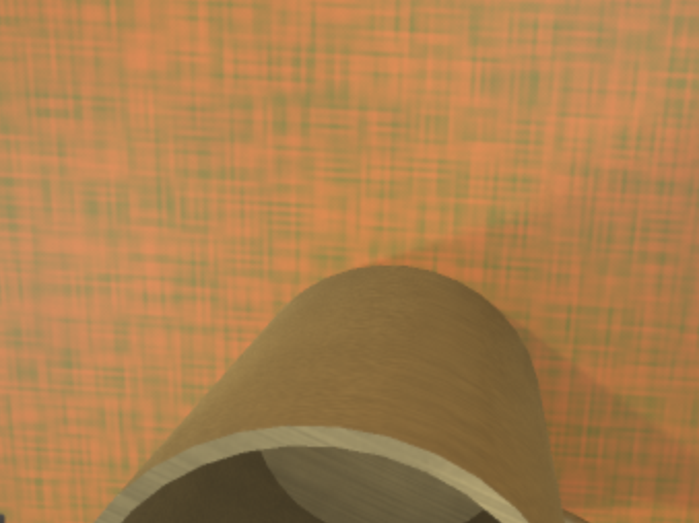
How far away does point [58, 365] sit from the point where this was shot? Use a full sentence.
Point [58, 365] sits 0.241 metres from the camera.
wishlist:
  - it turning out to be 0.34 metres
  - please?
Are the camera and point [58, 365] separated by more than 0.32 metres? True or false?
False.
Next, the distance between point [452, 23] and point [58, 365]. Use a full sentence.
A string stretched from point [452, 23] to point [58, 365] would measure 0.138 metres.
